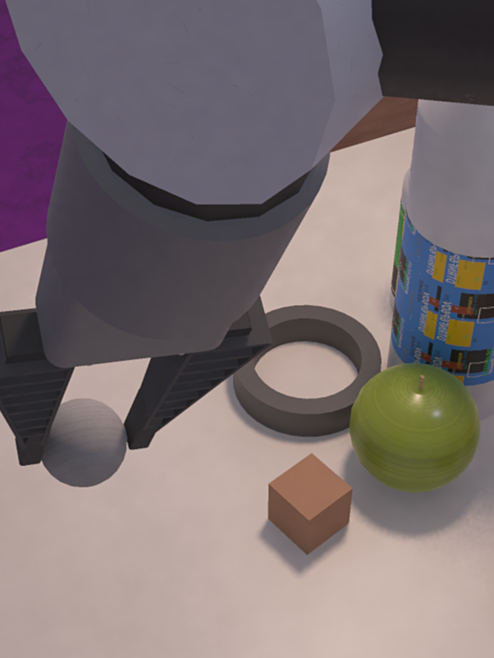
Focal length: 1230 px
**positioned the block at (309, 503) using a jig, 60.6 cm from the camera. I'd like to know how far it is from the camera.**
60.6 cm

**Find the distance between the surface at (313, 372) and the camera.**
70.6 cm

